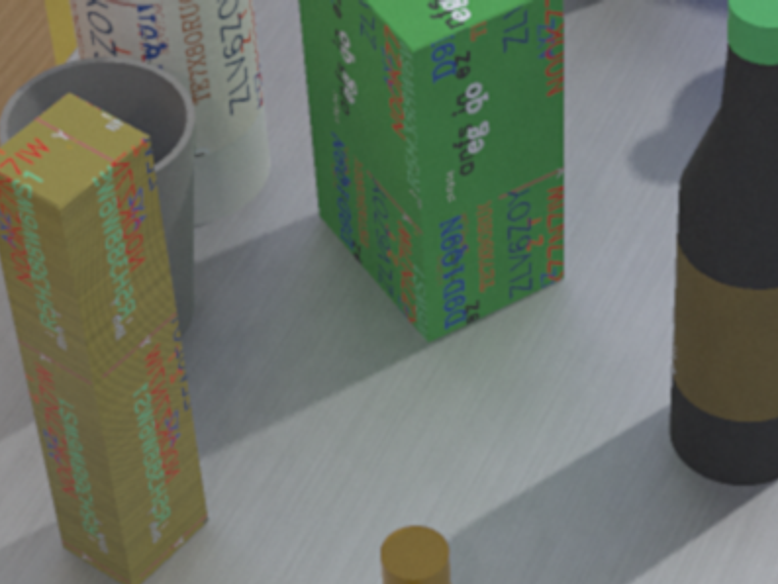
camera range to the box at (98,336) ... 39.7 inches
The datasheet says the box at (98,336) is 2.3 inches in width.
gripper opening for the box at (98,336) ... 2.3 inches
